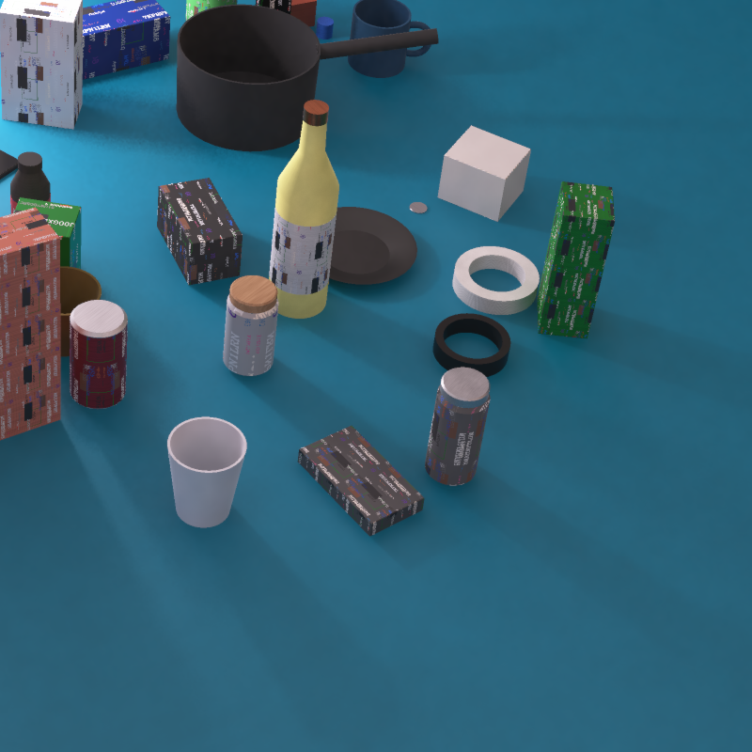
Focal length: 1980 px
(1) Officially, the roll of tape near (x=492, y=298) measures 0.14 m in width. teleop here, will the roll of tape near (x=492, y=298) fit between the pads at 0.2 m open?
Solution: Yes
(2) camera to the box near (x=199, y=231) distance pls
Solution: 3.18 m
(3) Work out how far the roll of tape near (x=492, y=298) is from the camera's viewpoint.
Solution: 3.24 m
